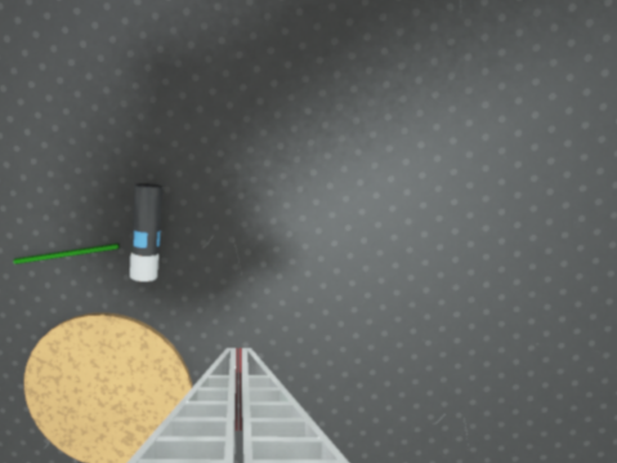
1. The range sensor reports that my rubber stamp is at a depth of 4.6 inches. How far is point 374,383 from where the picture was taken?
Approx. 10.2 inches
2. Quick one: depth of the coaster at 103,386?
Approx. 9.5 inches
